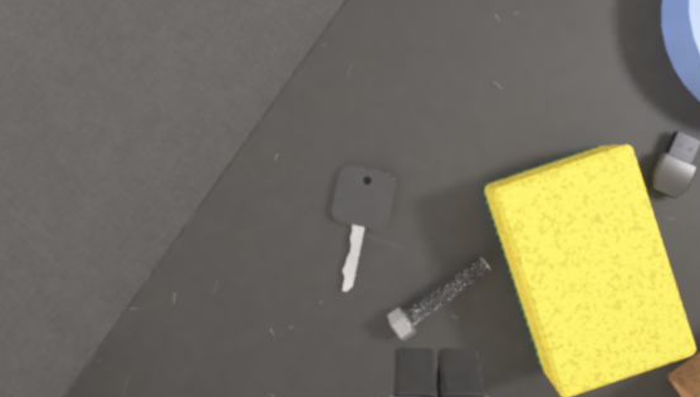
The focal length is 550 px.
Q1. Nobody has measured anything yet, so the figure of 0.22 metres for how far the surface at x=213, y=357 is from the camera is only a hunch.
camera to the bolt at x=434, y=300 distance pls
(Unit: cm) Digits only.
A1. 25

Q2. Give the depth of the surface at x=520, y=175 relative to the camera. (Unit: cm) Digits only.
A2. 23.6

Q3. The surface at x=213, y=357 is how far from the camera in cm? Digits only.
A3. 27

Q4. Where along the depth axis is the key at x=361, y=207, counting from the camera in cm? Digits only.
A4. 25.5

